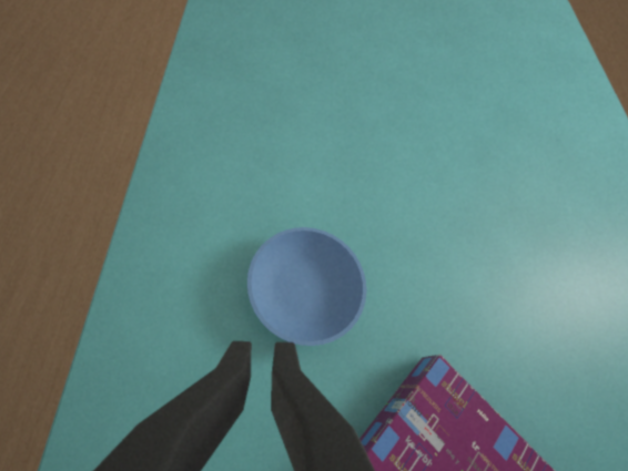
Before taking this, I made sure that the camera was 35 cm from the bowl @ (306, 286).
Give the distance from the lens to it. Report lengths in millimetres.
350mm
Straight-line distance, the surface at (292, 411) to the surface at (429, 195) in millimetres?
Approximately 375mm
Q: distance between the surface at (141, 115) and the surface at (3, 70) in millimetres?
Approximately 784mm
